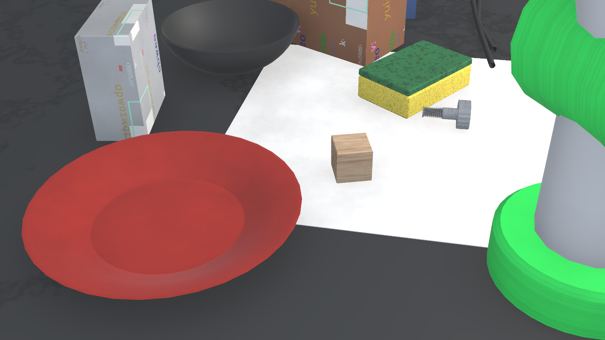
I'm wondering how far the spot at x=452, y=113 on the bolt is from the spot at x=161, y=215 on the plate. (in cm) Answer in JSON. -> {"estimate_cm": 25.1}
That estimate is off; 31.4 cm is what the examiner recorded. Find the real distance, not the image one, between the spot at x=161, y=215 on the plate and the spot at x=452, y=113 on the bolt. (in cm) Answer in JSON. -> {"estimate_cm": 31.4}
